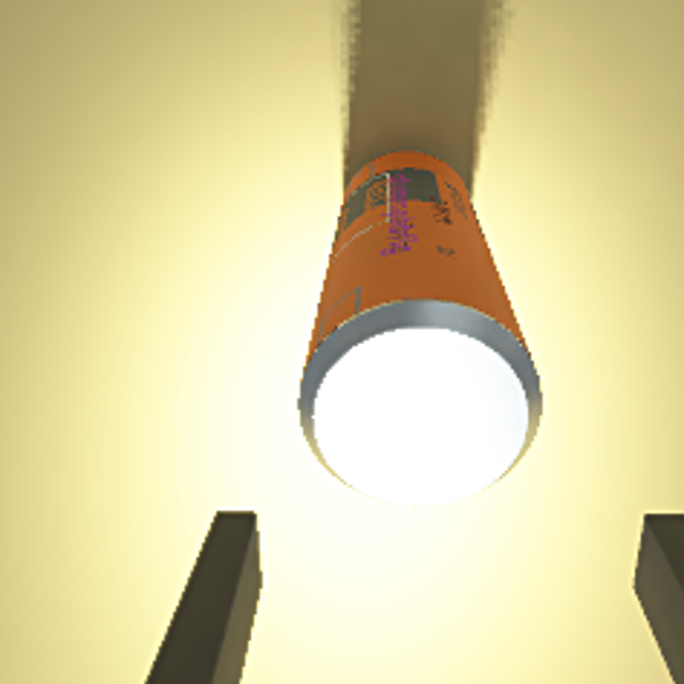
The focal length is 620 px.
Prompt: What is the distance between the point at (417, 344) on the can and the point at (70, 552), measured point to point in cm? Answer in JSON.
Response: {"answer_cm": 30}

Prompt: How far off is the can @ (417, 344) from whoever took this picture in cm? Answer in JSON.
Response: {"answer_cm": 12.6}

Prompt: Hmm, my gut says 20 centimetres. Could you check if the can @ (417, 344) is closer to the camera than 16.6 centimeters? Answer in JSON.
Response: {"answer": true}

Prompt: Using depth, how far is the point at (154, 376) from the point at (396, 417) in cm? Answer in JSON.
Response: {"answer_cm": 19.1}

